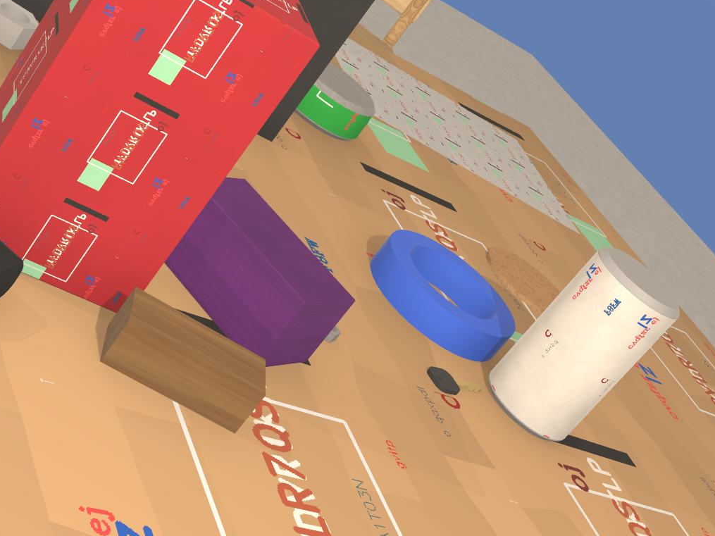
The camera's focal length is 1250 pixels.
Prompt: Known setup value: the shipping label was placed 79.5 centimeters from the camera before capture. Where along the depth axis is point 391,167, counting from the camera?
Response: I'd say 109.1 centimeters.

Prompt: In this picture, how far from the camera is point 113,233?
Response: Its depth is about 58.9 centimeters.

